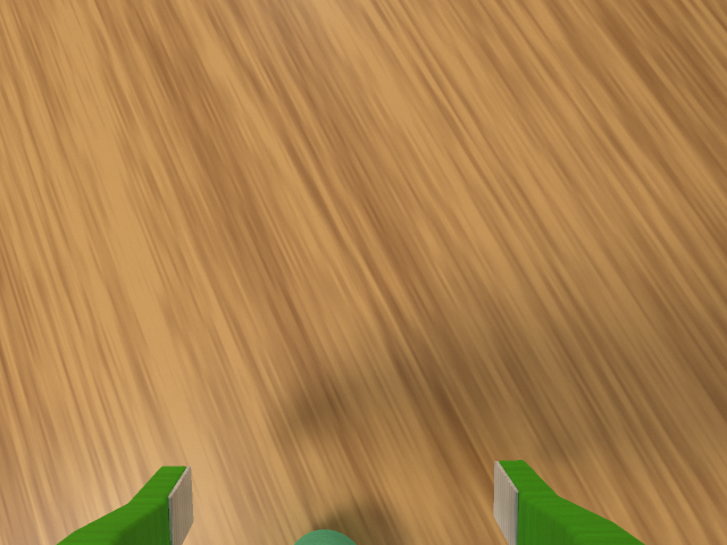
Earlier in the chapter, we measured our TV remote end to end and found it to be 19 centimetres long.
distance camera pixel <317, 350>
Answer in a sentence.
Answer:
The distance from the camera to pixel <317, 350> is 21 centimetres.
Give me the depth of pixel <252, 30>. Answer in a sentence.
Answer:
In camera coordinates, pixel <252, 30> has a depth of 24.3 centimetres.
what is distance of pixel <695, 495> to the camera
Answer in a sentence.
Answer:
Pixel <695, 495> is at a depth of 18.5 centimetres.
